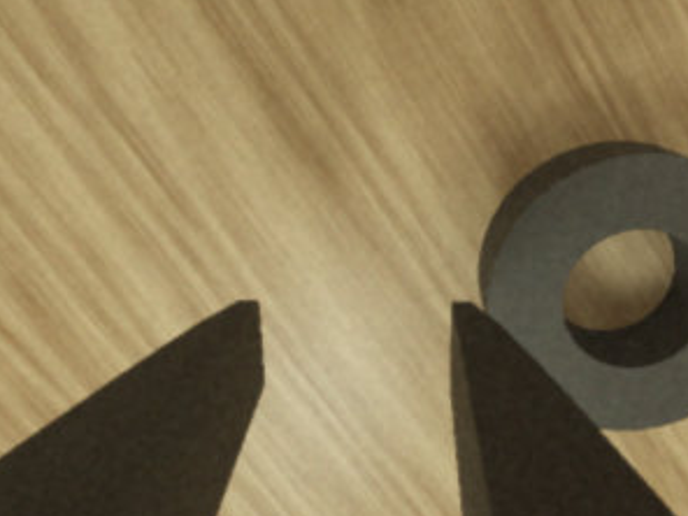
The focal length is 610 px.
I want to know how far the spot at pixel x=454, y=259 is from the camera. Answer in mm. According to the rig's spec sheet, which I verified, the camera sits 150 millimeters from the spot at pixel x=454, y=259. The depth is 150 millimeters.
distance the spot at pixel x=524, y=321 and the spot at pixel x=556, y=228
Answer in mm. 22 millimeters
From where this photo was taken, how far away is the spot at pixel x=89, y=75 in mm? That's 144 millimeters.
